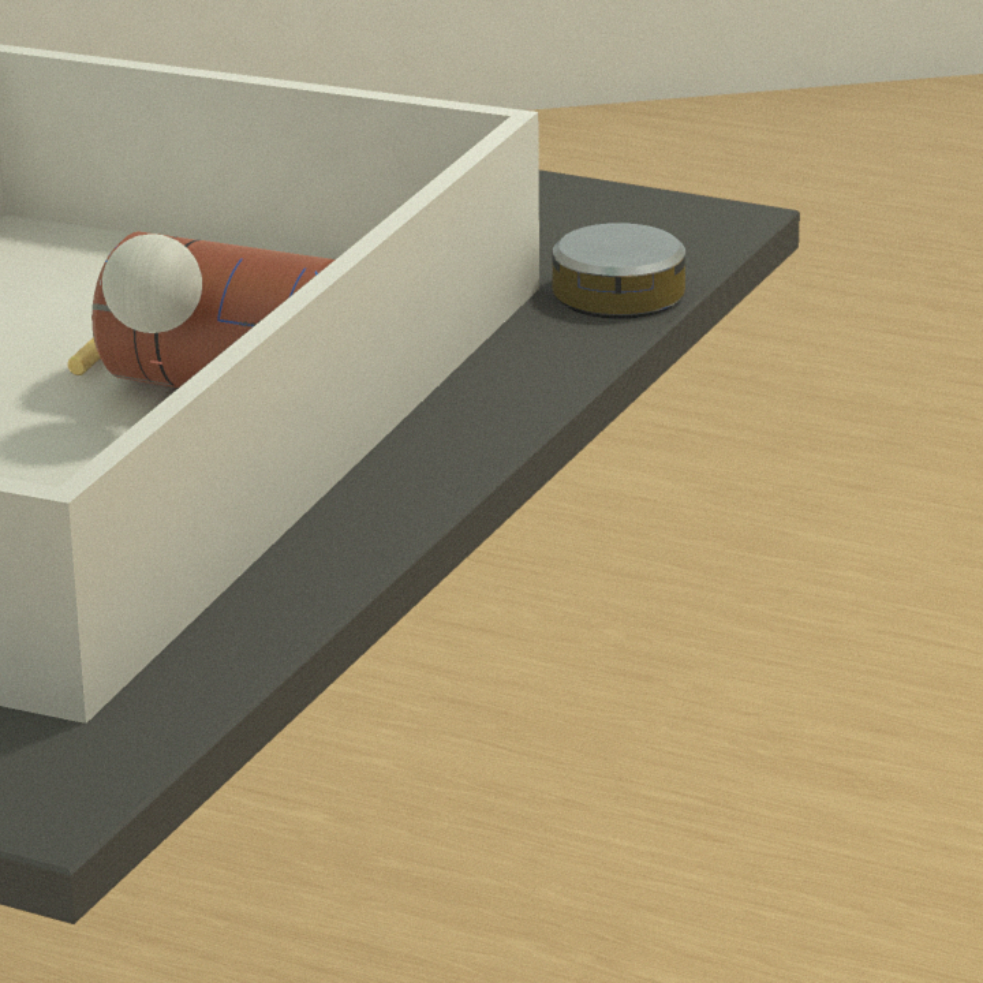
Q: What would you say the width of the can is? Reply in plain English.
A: The span of the can from edge to edge is 0.08 m.
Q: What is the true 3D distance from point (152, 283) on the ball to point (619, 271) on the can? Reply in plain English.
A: Taking depth into account, point (152, 283) on the ball and point (619, 271) on the can are 0.33 m apart.
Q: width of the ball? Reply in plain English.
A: The physical width of the ball comes out to 0.06 m.
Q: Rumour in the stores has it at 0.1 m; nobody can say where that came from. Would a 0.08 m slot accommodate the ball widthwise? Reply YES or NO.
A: YES
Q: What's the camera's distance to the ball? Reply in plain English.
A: Measured from the camera, the ball is 1.81 m away.
